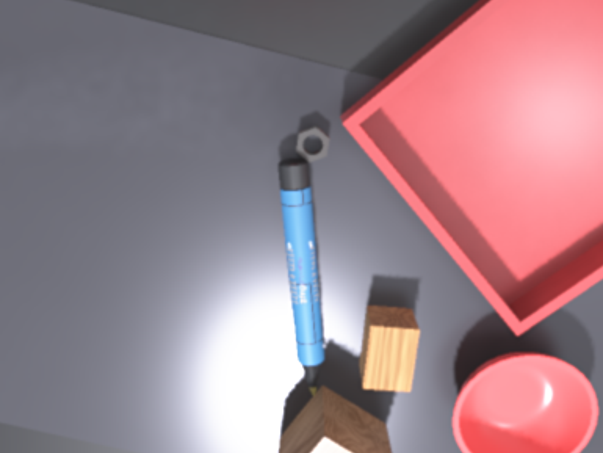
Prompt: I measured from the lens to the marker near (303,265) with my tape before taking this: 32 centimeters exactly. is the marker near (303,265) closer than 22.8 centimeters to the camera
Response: no

